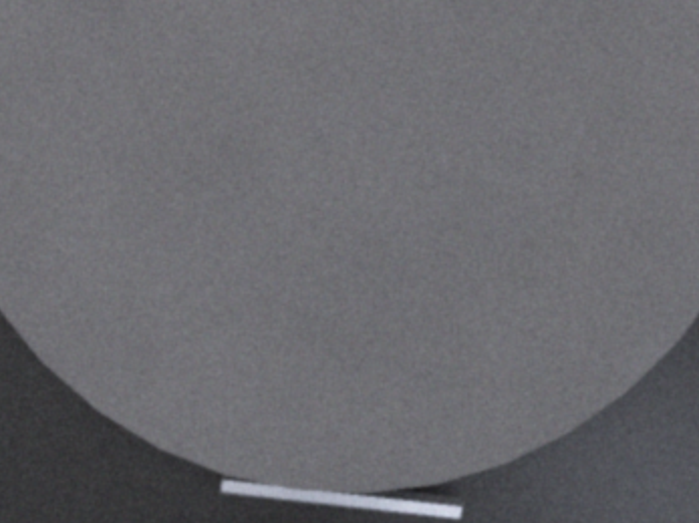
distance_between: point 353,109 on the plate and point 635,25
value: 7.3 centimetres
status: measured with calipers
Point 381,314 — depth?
roughly 23.6 centimetres
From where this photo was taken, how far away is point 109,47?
roughly 21.6 centimetres
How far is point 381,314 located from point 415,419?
roughly 2.8 centimetres
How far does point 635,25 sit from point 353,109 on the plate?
7.3 centimetres
